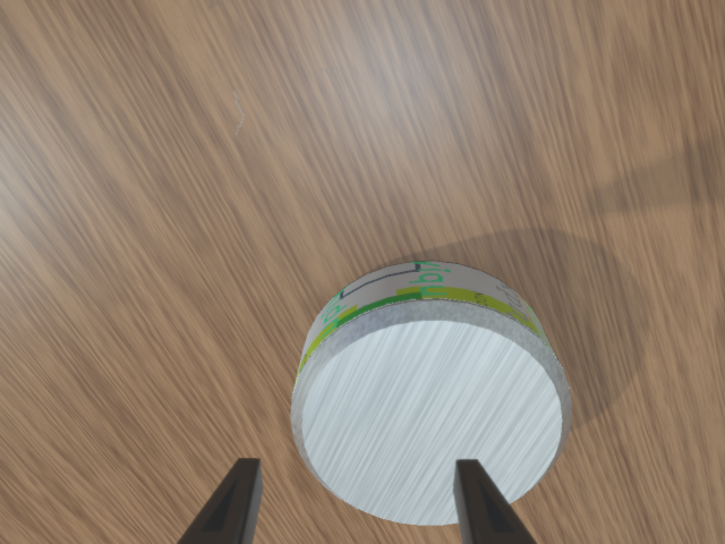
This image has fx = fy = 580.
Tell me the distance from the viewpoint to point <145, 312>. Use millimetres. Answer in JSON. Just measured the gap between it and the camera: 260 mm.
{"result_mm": 260}
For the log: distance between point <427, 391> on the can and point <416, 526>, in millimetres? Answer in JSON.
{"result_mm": 131}
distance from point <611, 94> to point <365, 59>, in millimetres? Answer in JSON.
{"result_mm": 92}
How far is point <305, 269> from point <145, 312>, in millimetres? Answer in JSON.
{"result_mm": 76}
